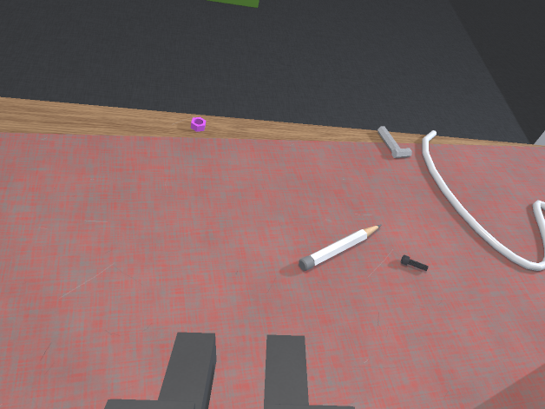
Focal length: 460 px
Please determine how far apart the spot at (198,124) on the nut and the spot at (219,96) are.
~46.6 inches
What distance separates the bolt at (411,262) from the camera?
~14.6 inches
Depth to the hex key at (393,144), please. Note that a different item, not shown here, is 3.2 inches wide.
~18.5 inches
